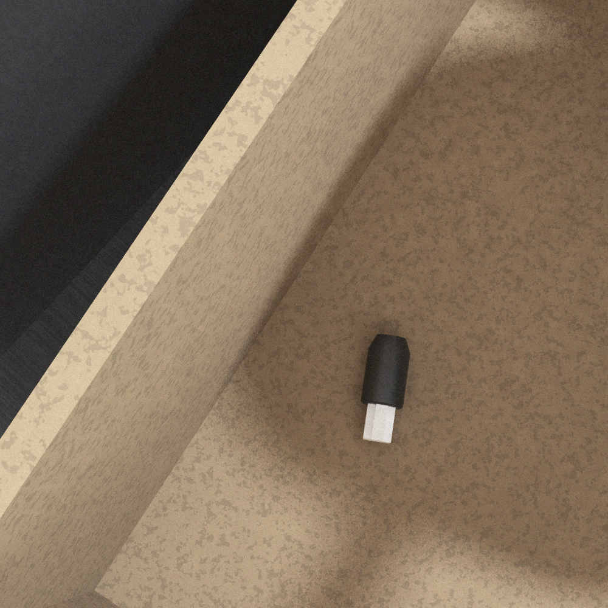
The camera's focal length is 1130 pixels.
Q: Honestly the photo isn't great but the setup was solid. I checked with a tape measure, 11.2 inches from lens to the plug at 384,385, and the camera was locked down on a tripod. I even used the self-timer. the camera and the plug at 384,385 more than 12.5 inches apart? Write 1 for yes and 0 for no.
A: 0
